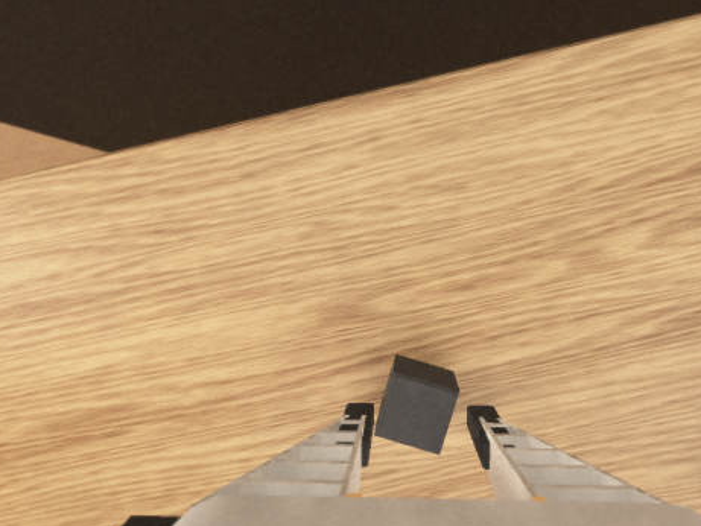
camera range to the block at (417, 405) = 18 cm.
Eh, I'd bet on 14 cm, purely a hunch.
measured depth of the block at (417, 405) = 18 cm.
